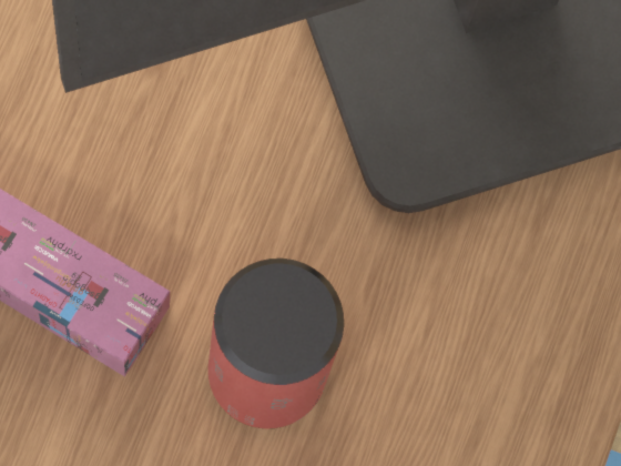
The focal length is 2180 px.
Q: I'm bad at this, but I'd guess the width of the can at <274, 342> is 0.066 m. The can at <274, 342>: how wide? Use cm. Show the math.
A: Depth ~ 109.7 cm
Edge pixels: (213, 323), (333, 363)
Apparent size = sqrt((333 - 213)**2 + (363 - 323)**2) = 126 px
Real size = depth * apparent size / focal length = 109.7 * 126 / 2180 = 6.3 cm
